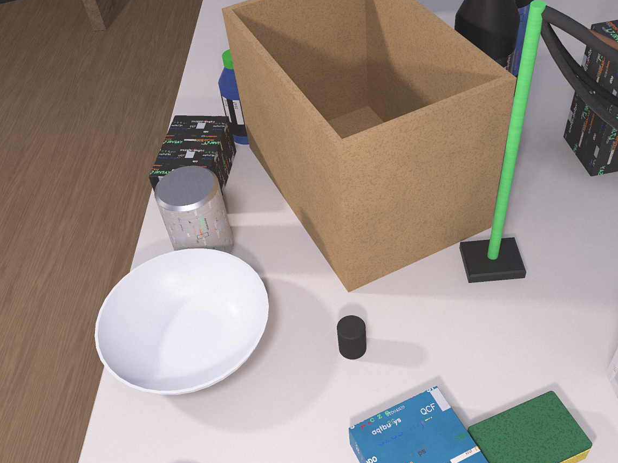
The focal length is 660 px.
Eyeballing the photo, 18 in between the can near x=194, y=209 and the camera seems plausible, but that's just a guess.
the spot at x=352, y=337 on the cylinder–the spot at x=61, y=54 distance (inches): 87.4
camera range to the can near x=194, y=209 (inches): 28.9
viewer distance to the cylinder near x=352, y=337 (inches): 26.7
